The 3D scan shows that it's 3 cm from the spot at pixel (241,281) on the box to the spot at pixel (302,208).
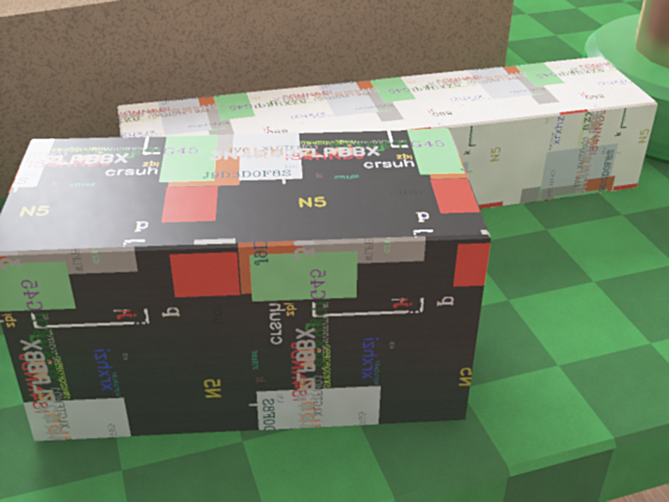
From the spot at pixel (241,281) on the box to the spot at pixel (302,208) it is 3 cm.
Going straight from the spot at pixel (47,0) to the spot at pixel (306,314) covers 45.6 cm.
